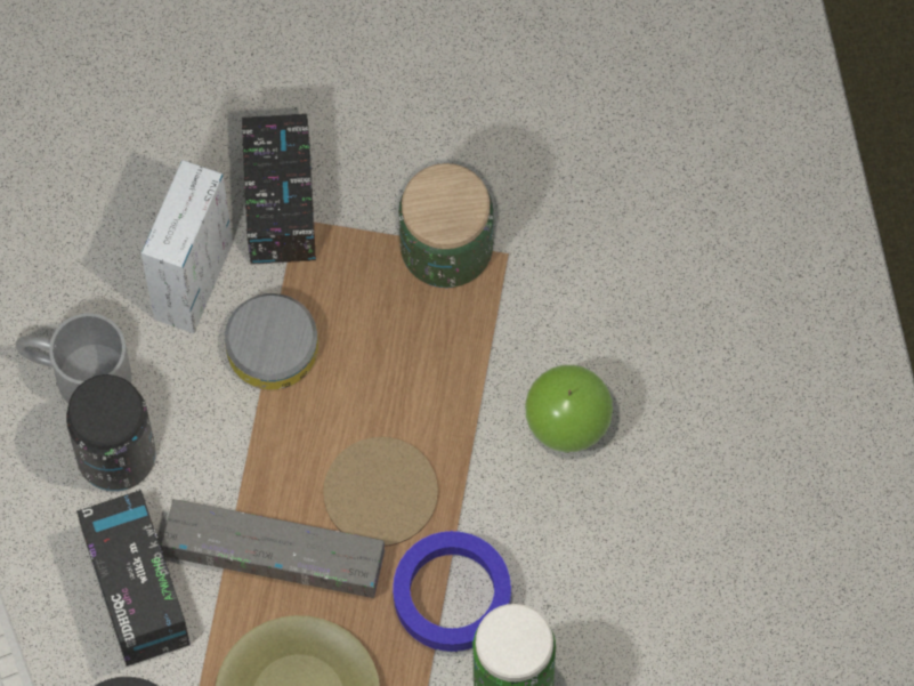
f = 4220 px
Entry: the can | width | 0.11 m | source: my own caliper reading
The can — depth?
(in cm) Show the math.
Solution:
True span ≈ 11.0 cm (as stated)
Opposite edges: (225, 341), (317, 341)
Span in pixels = 317 - 225 = 92 px
Distance = focal length * true span / span in pixels = 4220 * 11.0 / 92 = 504.6 cm
